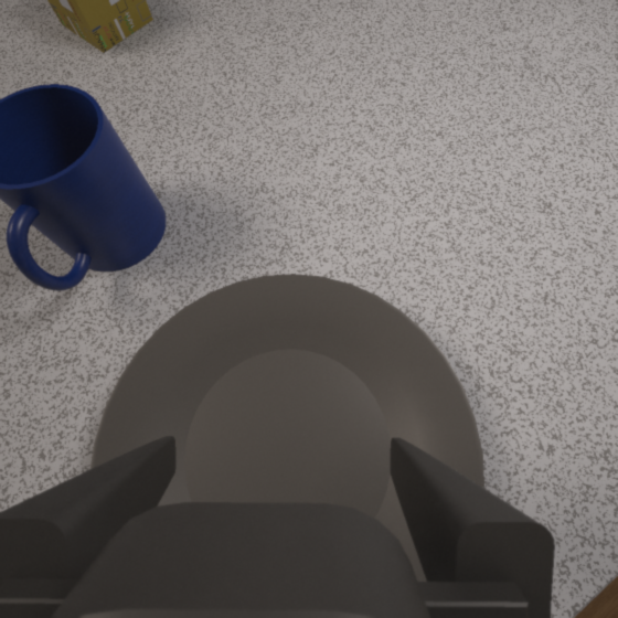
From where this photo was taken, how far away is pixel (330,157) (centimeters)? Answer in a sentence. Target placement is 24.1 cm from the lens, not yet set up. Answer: The distance between the lens and pixel (330,157) is 33.5 cm.
